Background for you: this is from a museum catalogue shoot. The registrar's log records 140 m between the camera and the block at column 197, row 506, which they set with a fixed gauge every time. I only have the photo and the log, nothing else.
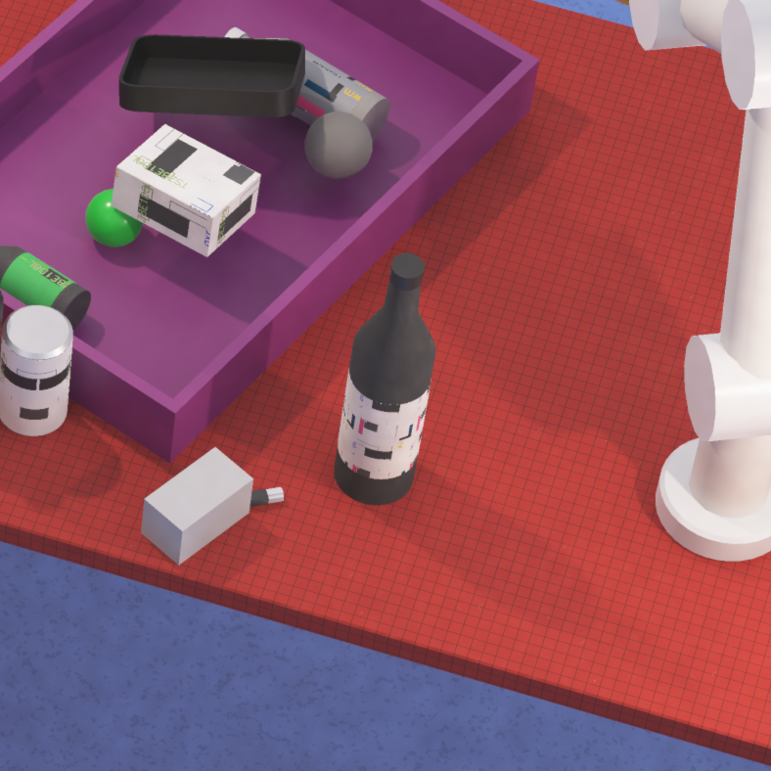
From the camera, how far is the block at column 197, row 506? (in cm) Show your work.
140 m can't be right, so I'll go by the picture.
Actual size ~ 10.9 cm
Edges: (149, 540), (244, 470)
Apparent size = sqrt((244 - 149)**2 + (540 - 470)**2) = 118 px
Focal length ~ 4460 px
Distance = focal length * actual size / apparent size = 4460 * 10.9 / 118 = 412.0 cm
